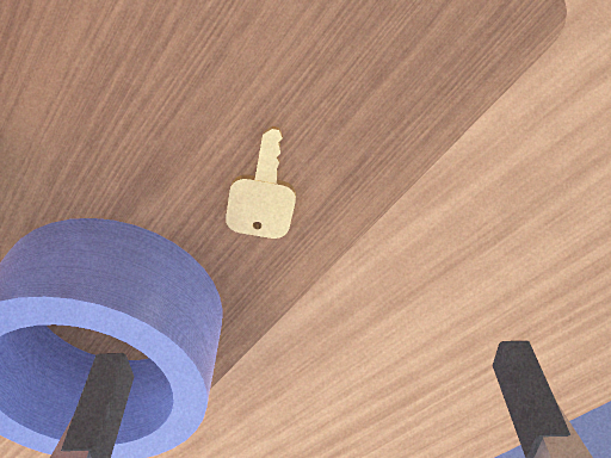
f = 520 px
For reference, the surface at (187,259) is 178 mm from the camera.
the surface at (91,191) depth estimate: 166 mm
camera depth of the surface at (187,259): 178 mm
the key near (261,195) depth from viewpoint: 163 mm
